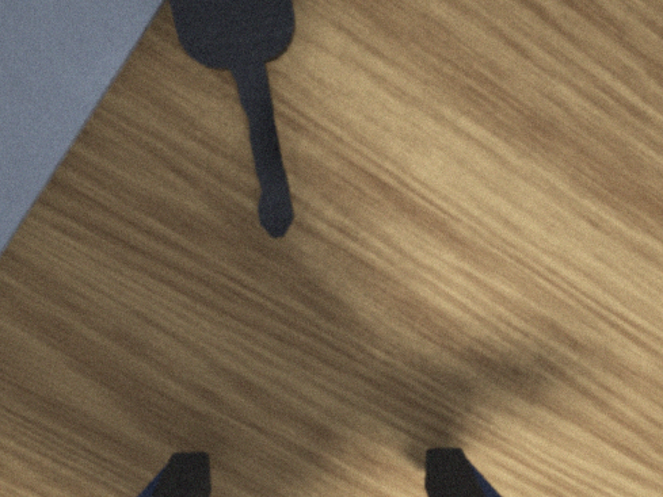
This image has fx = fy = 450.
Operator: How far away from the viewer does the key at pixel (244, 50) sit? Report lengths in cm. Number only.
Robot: 7.6
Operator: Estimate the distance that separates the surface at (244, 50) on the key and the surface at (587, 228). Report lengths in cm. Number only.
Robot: 7.1
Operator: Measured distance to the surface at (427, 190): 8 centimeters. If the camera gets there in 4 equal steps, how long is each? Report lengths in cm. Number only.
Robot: 2
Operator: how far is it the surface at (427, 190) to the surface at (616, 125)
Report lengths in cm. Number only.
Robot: 3.3
